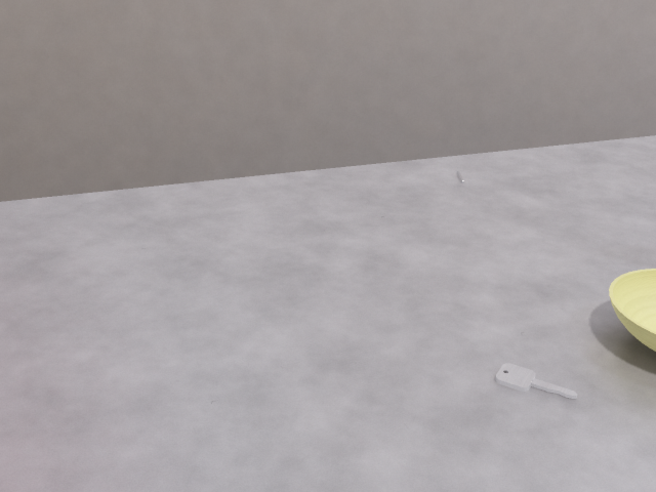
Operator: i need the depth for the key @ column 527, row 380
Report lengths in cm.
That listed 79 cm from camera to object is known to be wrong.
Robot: 55.7 cm.
